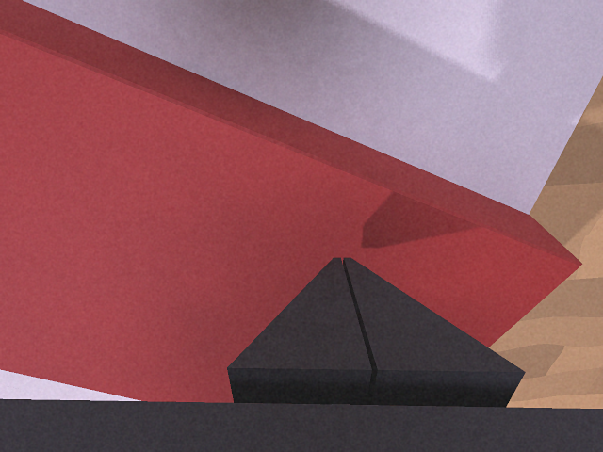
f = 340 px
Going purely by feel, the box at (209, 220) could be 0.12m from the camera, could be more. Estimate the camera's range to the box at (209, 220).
Estimated at 0.104m.

